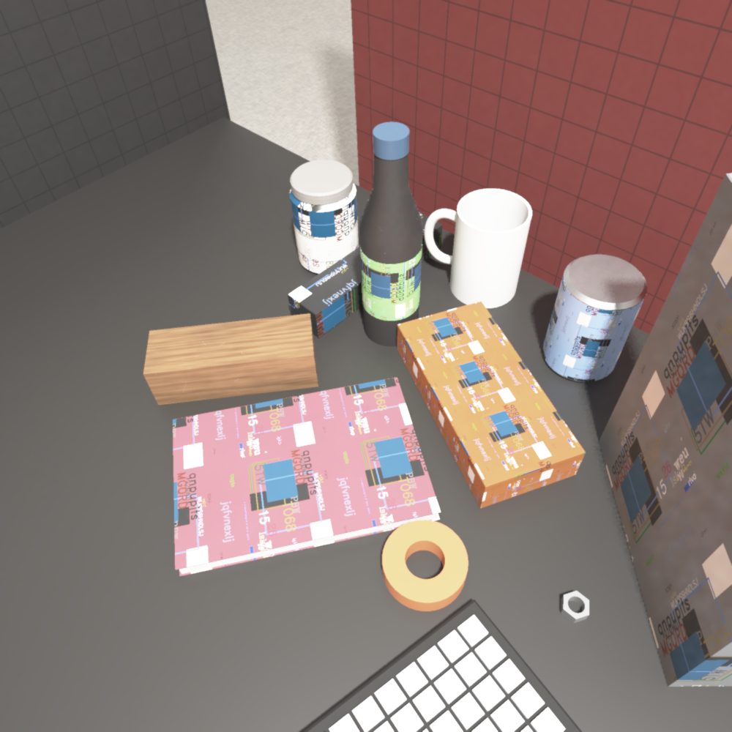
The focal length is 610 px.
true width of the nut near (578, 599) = 2.2 centimetres
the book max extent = 22.1 centimetres
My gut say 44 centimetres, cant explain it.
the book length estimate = 22.1 centimetres
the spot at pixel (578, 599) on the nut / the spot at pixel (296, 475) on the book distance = 25.2 centimetres
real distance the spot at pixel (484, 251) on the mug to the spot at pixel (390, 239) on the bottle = 12.9 centimetres
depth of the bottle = 55.3 centimetres
